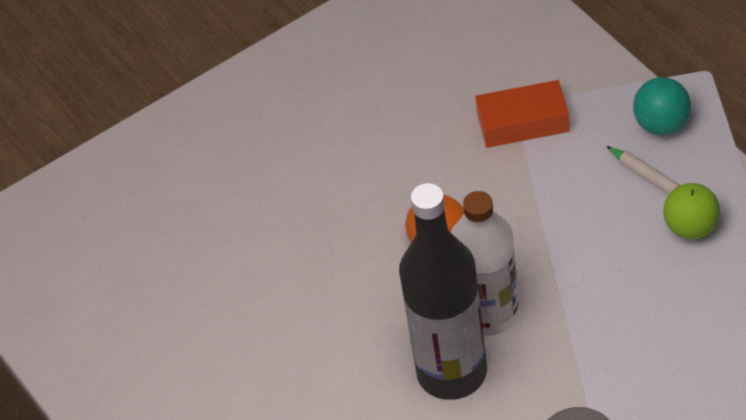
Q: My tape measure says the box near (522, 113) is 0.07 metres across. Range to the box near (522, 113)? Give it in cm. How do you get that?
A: Real span = 7.0 cm, as given
Edges: (518, 88), (527, 139)
Span in pixels = √((527 − 518)² + (139 − 88)²) = 52 px
Focal length ≈ 1950 px
Distance = focal length × real span ÷ span in pixels = 1950 × 7.0 ÷ 52 = 262.5 cm
